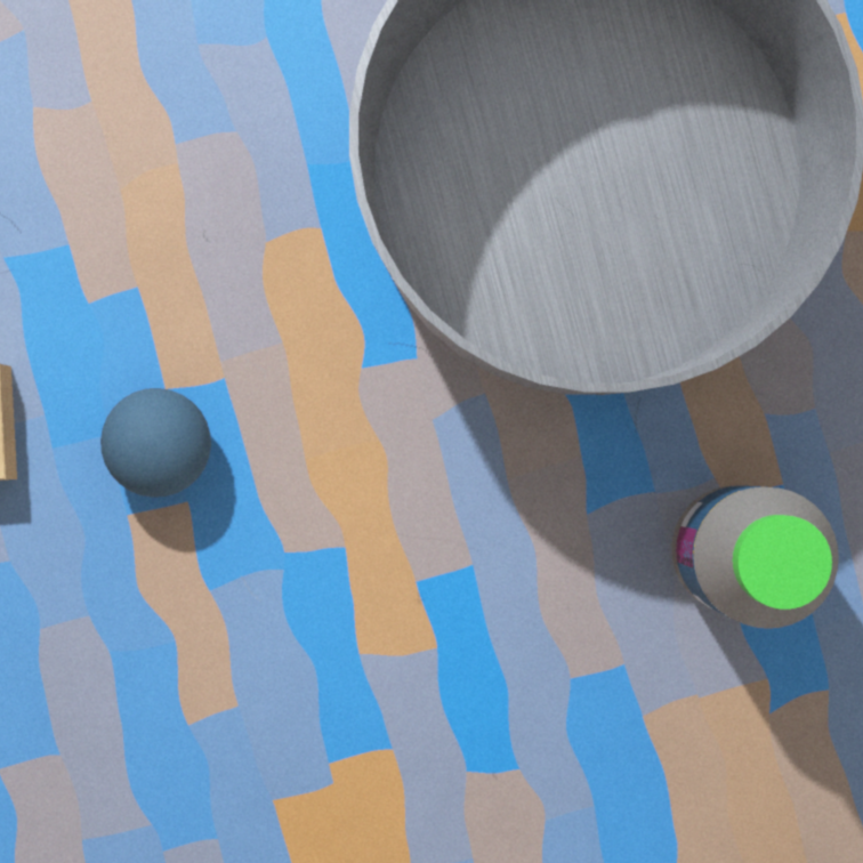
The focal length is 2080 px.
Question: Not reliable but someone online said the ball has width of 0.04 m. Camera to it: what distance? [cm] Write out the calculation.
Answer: True size ≈ 3.9 cm
Edge pixels: (117, 481), (193, 404)
Size in the image = √((193 - 117)² + (481 - 404)²) = 108 px
Depth = focal length · true size / size in the image = 2080 · 3.9 / 108 = 75.1 cm
